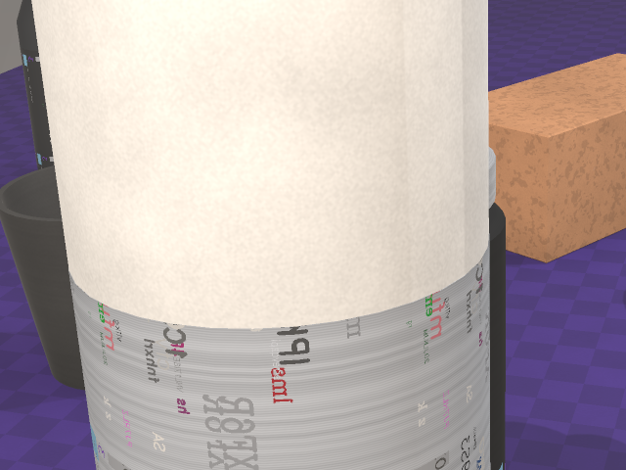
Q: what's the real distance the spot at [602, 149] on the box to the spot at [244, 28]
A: Estimated: 18.6 inches.
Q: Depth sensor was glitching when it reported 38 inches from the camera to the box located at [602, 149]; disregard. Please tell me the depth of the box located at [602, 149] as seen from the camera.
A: Roughly 25.1 inches from the viewpoint.
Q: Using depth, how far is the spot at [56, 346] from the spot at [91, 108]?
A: Straight line: 12.9 inches.
